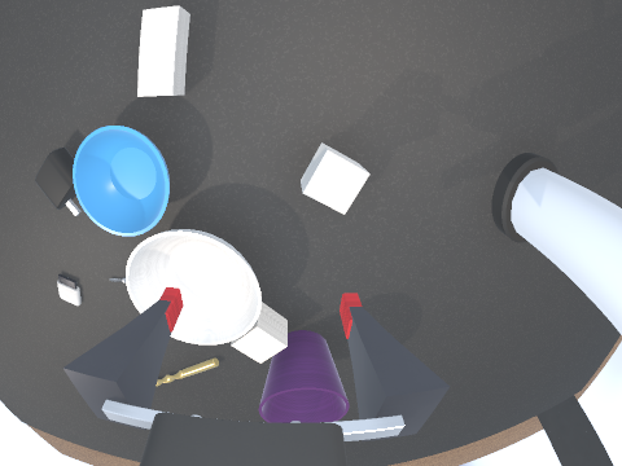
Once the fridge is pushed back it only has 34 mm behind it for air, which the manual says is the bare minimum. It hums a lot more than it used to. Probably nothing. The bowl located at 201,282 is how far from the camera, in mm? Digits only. 259
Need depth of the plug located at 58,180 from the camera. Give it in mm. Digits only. 180
